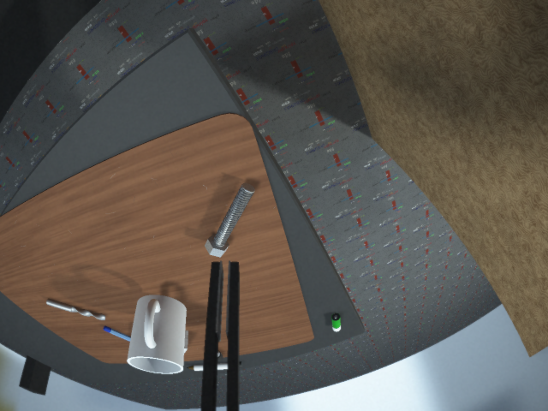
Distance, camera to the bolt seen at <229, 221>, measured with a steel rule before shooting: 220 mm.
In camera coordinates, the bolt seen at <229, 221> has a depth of 220 mm.
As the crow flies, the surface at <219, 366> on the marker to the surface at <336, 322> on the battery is 278 mm.
